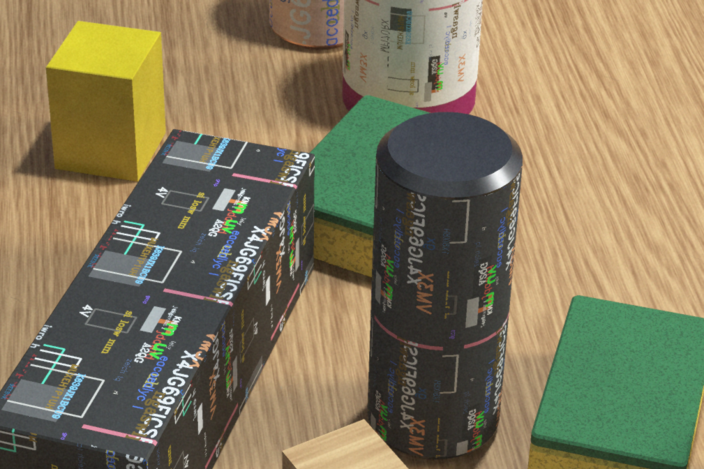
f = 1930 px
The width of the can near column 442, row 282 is 52 millimetres.
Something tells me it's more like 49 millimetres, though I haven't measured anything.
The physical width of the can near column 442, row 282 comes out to 52 millimetres.
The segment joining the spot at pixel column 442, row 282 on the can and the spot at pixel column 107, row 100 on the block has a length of 247 millimetres.
